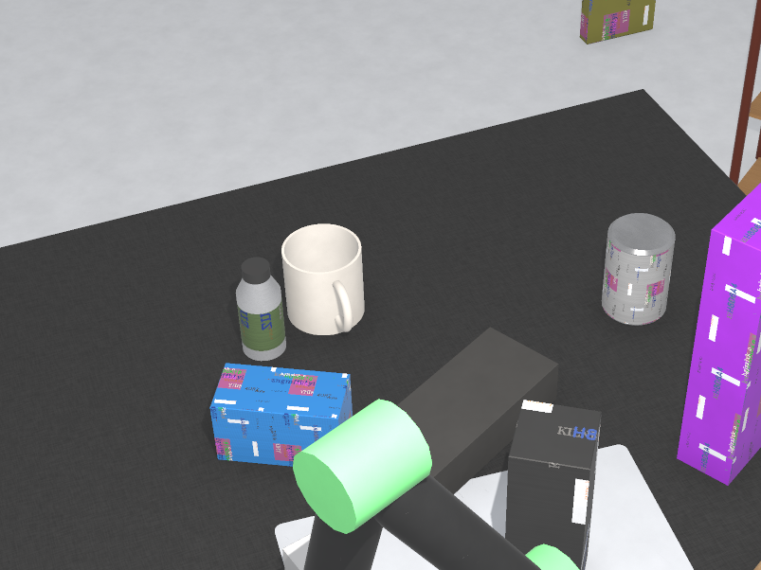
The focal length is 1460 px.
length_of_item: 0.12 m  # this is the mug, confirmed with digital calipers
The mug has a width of 0.08 m.
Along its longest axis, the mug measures 0.12 m.
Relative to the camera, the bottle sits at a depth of 1.5 m.
